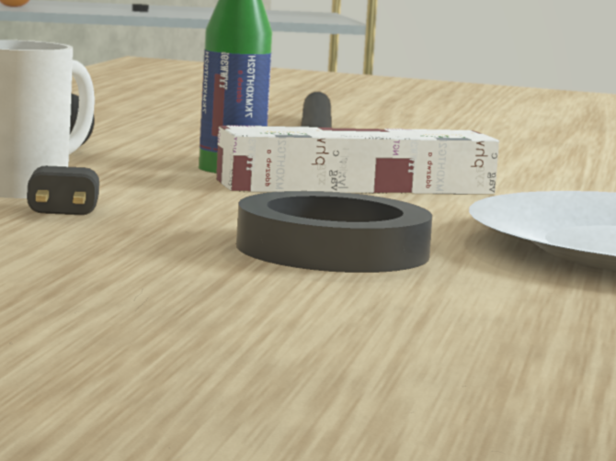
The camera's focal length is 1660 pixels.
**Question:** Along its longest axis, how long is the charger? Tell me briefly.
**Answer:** Around 4.3 cm long.

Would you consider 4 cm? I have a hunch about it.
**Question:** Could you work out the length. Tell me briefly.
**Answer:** 4.3 cm or so.

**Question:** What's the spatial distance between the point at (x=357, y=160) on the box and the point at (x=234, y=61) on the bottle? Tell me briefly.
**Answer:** It's about 11.3 cm.

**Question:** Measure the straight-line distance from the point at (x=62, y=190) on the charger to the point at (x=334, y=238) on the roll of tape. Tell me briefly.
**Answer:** ~19.2 cm

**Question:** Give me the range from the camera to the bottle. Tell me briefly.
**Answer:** It's about 115 cm away.

